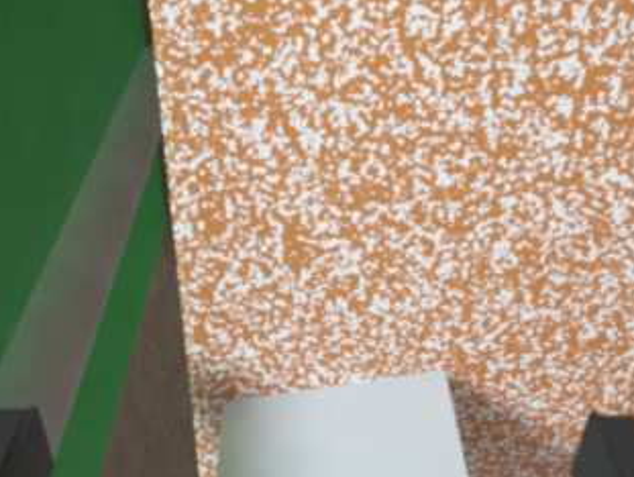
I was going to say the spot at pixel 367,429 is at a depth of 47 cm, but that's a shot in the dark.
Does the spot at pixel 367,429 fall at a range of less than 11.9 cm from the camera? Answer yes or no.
no
